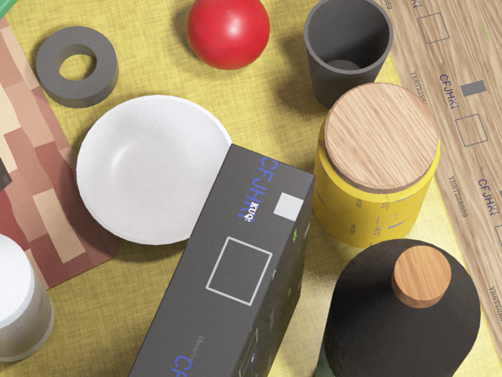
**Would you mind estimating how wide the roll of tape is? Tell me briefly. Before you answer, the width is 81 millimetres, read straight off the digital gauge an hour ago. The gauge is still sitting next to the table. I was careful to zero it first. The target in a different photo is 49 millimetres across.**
81 millimetres

